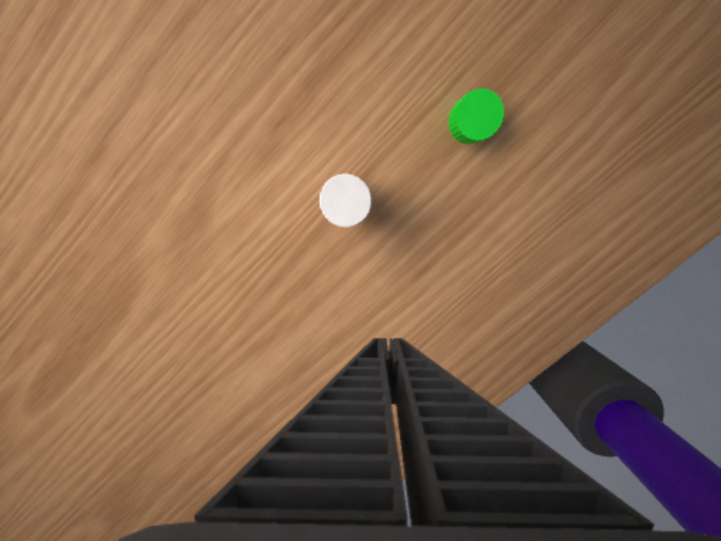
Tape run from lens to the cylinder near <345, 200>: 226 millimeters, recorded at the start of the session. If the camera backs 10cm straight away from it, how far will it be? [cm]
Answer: 32.6cm
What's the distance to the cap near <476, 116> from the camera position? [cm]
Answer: 26.5cm
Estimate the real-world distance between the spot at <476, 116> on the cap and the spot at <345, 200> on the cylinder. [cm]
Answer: 13.4cm
